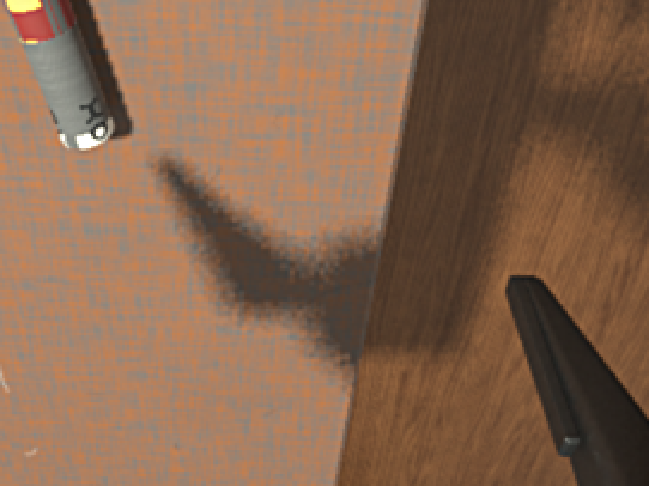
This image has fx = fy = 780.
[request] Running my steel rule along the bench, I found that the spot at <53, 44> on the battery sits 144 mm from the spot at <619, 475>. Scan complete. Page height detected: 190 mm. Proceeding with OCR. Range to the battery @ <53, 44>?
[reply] 175 mm
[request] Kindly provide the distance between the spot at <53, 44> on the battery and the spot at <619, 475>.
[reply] 144 mm
